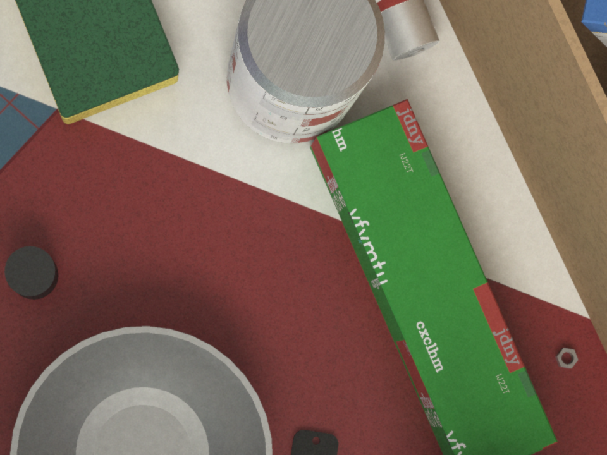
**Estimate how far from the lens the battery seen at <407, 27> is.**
0.878 m

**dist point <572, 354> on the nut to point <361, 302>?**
0.111 m

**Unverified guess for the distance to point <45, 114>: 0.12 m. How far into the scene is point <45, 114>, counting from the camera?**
1.541 m

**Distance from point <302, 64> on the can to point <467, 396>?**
0.19 m

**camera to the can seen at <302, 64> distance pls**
0.774 m

